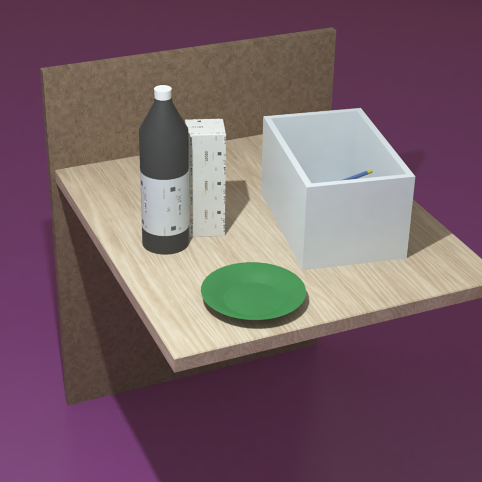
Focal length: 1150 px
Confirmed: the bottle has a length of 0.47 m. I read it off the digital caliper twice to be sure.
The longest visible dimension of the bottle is 0.47 m.
